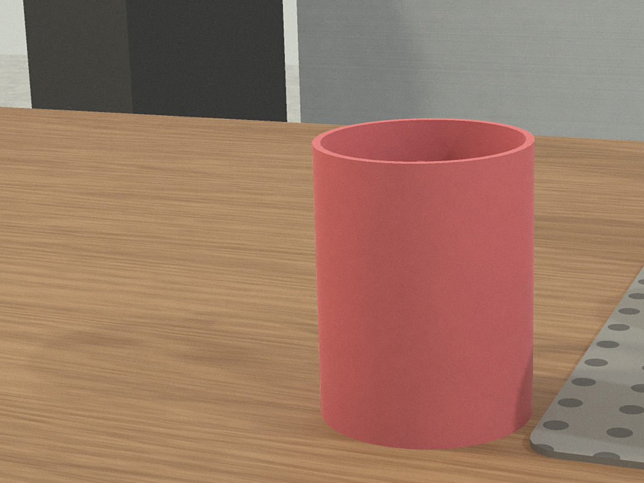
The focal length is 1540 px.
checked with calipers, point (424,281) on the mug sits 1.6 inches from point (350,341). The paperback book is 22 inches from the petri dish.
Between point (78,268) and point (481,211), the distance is 13.1 inches.
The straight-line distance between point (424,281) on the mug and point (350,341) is 1.6 inches.
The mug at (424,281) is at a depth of 22.2 inches.
